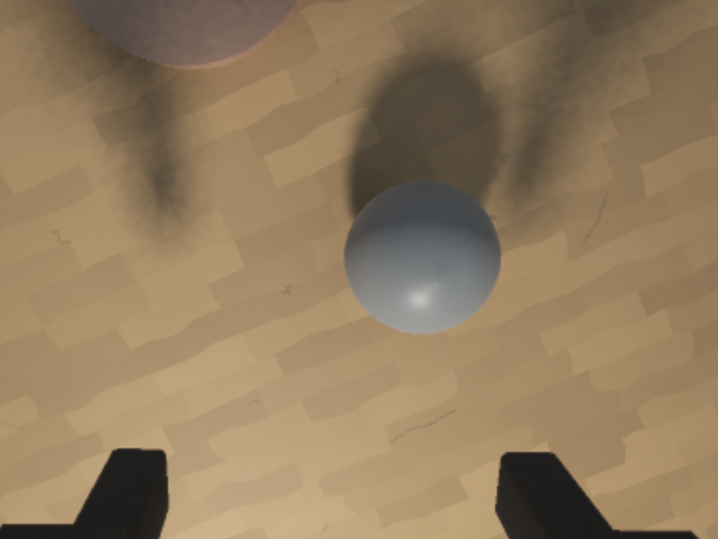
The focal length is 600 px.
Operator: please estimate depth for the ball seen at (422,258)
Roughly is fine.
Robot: 15 cm or so.
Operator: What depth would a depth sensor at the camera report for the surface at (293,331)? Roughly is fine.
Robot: It's 20 cm away.
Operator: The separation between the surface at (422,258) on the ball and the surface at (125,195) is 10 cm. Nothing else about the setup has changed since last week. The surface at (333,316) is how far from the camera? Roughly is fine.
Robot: It's 21 cm away.
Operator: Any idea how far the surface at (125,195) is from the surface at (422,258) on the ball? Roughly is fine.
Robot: According to the information above, 10 cm.
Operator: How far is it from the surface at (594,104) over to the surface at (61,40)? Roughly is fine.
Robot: I get 17 cm.
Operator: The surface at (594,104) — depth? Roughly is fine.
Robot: 21 cm from the camera.
